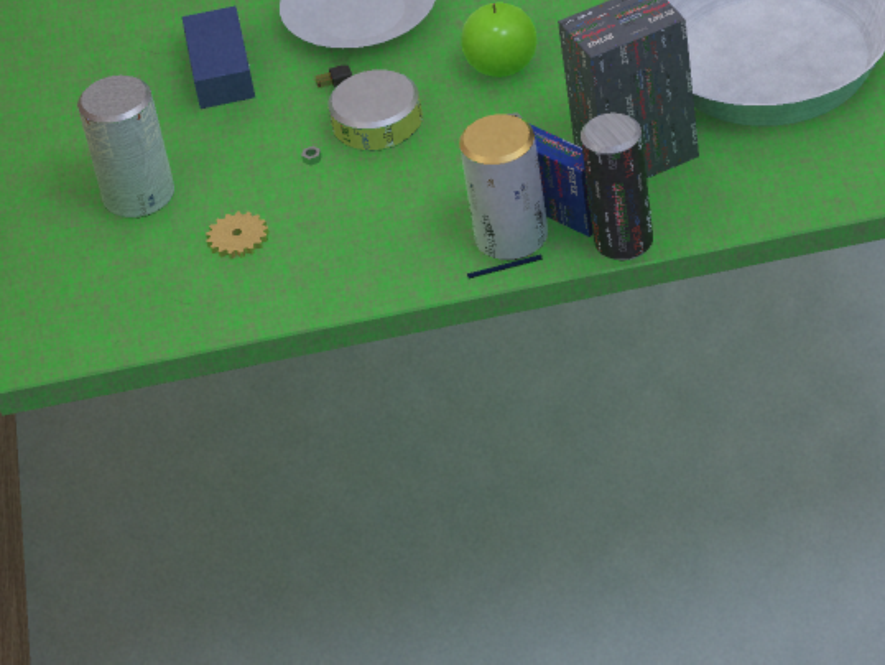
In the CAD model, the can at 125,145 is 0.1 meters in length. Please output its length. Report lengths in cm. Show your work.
Actual size ≈ 10.0 cm, as given
So the length is 10.0 cm.
